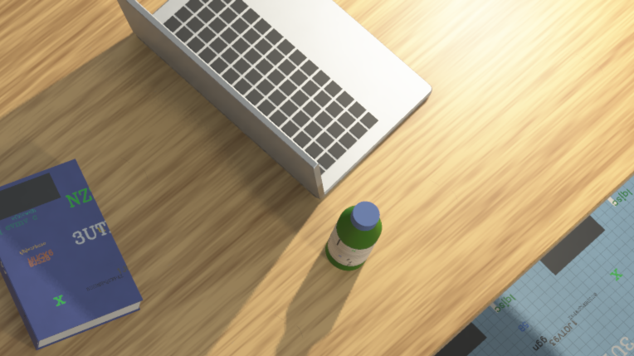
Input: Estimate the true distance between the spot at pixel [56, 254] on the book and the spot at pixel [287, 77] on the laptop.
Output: 0.37 metres
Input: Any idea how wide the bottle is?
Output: 0.05 metres
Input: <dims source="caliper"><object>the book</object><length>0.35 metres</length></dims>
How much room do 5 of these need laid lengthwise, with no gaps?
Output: 1.75 metres
